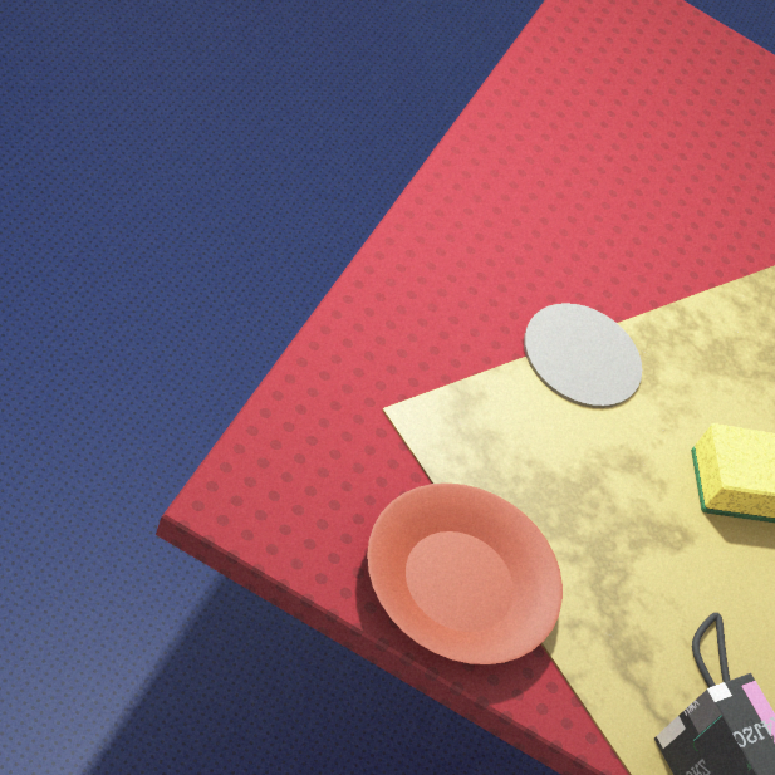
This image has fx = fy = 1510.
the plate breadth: 5.5 inches
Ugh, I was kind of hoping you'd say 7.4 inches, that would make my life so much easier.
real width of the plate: 5.5 inches
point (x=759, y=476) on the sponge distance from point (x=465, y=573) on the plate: 9.9 inches
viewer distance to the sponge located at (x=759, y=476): 44.9 inches
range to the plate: 41.2 inches
